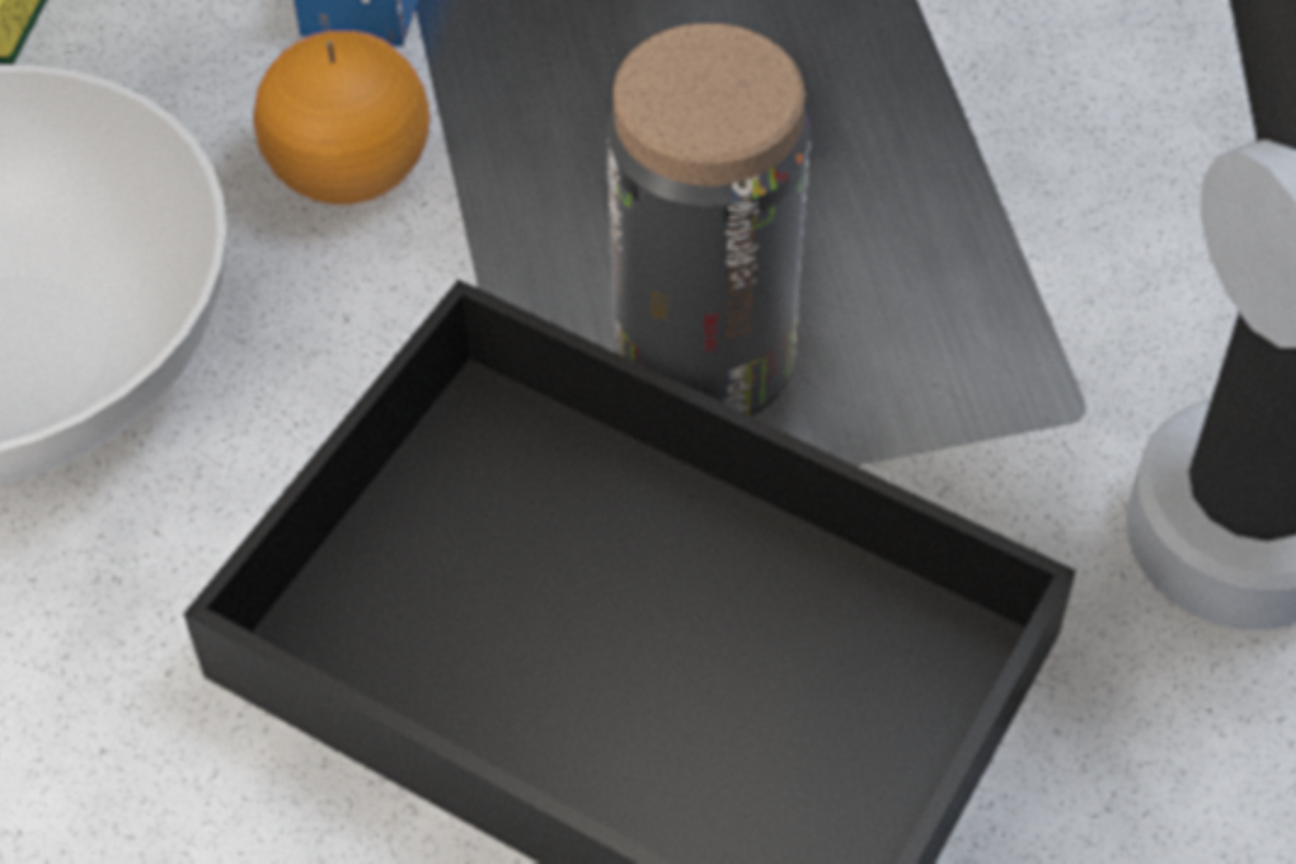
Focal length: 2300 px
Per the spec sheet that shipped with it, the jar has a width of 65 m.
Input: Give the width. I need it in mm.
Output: 65 m can't be right. It looks like about 65mm.
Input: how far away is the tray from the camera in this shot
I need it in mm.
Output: approx. 800mm
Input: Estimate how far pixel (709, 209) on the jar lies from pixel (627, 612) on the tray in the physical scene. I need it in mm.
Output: approx. 151mm
